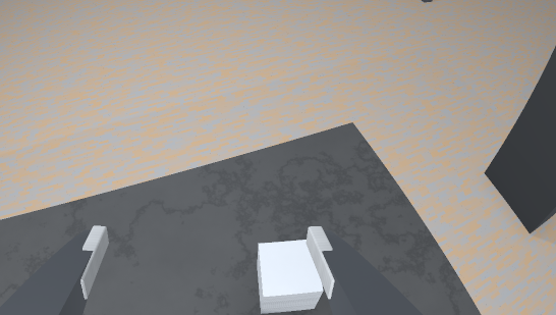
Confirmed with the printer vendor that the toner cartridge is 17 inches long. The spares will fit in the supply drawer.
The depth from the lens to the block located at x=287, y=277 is 13.3 inches.
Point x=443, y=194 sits 61 inches from the camera.
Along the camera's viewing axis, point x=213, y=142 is 65.6 inches out.
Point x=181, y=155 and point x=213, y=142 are 6 inches apart.
